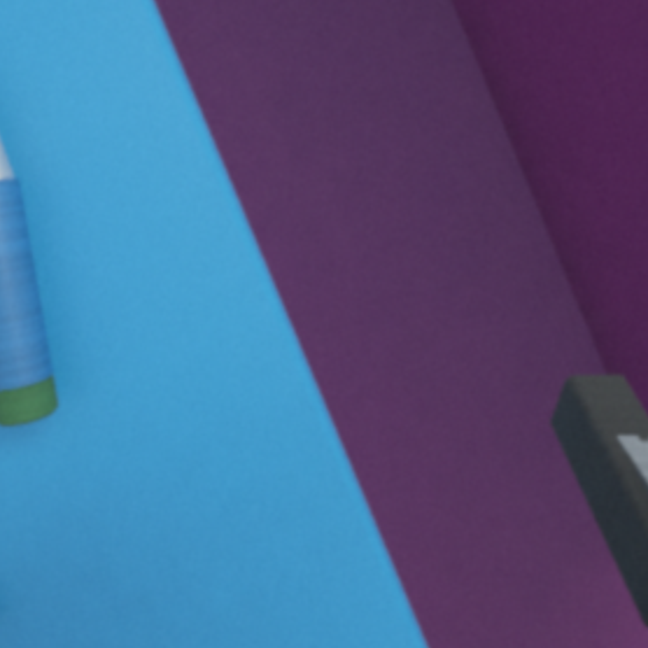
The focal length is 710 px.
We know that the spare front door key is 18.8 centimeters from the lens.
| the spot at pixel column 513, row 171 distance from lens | 99.2 centimeters. |
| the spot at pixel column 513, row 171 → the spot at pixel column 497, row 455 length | 39.7 centimeters. |
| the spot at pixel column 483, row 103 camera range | 97 centimeters. |
